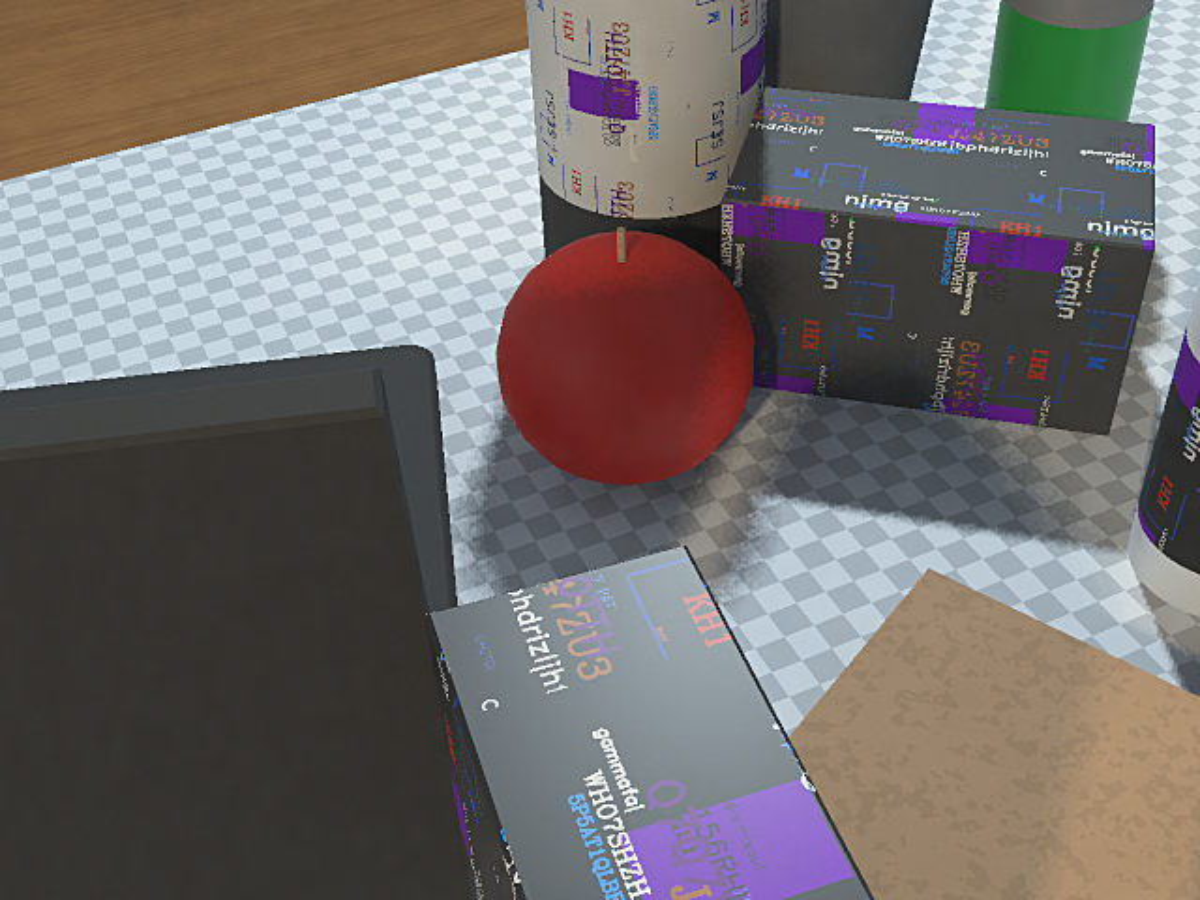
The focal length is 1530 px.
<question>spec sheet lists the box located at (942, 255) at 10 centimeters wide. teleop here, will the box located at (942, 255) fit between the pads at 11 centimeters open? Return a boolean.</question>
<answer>true</answer>
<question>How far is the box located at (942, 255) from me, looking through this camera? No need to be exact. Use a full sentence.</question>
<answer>The distance from the camera to the box located at (942, 255) is 36 centimeters.</answer>
